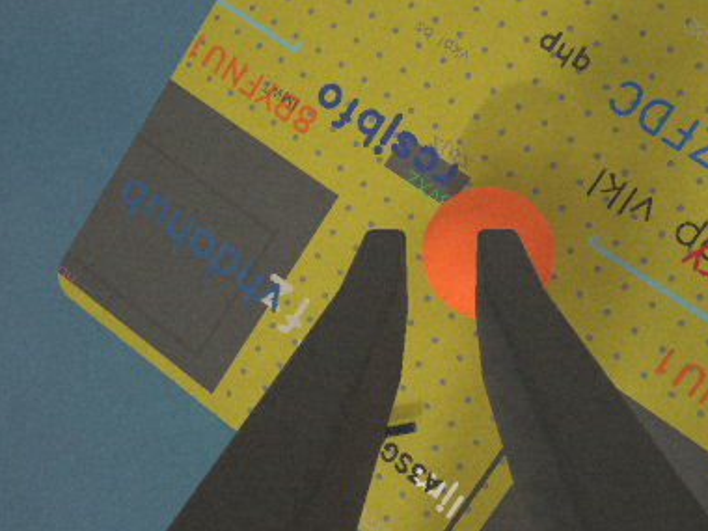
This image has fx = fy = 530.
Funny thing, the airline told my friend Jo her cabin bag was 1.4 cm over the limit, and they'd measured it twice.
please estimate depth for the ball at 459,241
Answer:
23.4 cm
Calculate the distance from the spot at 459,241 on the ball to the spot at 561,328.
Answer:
15.3 cm
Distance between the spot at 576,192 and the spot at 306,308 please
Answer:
17.2 cm
